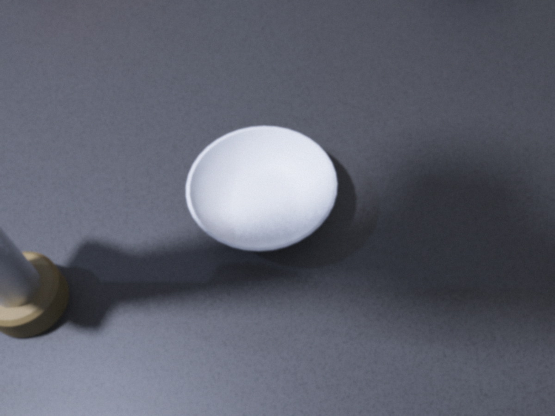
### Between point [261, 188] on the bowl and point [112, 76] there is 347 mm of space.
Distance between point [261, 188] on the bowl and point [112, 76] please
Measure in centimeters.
34.7 cm

